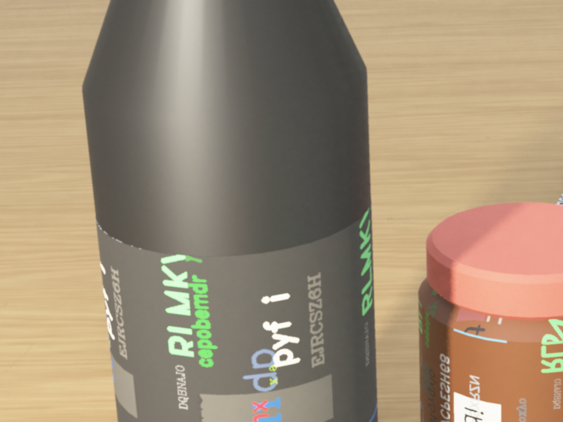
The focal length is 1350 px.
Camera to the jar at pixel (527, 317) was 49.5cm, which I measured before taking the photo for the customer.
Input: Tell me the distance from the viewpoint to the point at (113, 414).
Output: 69.7cm.
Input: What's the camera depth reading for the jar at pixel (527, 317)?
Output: 49.5cm from the camera.
